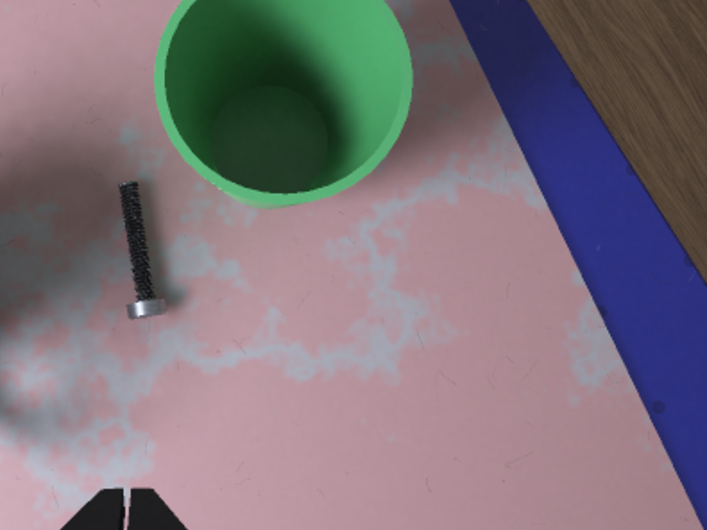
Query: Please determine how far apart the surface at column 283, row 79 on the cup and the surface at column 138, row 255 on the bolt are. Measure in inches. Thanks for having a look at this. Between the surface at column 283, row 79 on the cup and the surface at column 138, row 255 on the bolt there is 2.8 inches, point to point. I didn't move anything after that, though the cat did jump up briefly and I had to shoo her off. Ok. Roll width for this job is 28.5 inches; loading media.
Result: It comes to 2.8 inches.
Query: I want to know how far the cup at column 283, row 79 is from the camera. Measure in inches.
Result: The depth is 10.9 inches.
